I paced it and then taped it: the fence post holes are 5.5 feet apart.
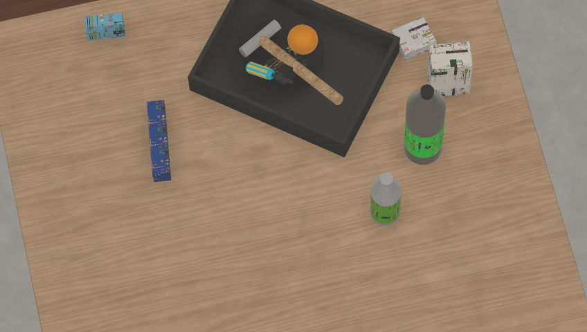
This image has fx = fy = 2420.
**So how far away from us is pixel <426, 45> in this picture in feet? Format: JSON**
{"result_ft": 18.5}

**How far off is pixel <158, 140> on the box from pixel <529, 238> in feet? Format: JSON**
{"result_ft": 2.9}

